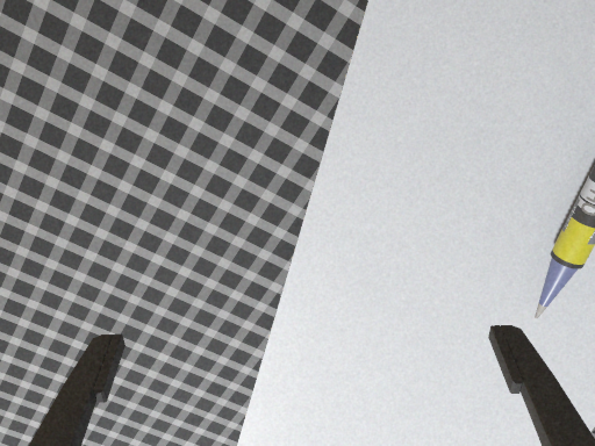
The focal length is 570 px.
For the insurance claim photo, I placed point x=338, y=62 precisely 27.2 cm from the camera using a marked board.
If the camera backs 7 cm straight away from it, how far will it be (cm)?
34.2 cm

